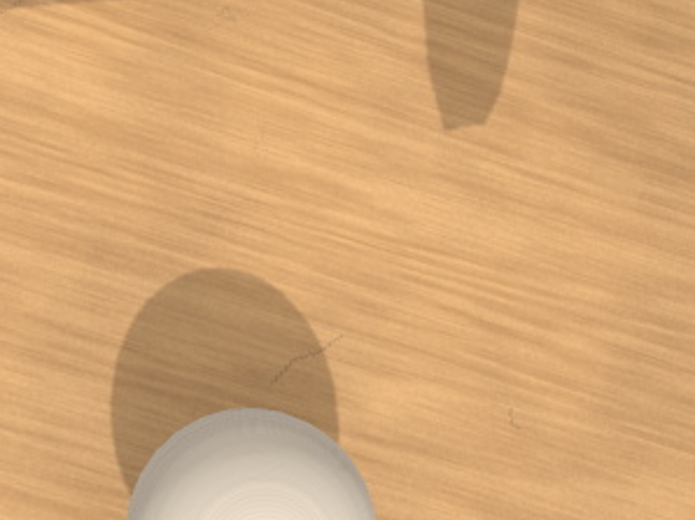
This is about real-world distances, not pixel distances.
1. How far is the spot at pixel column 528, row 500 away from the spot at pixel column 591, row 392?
23 mm
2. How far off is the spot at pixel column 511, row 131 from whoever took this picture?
198 mm
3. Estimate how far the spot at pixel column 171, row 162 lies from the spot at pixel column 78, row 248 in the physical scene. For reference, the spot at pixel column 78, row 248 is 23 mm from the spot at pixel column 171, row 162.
23 mm
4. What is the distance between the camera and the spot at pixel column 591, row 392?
194 mm
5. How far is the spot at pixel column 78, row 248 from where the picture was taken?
177 mm
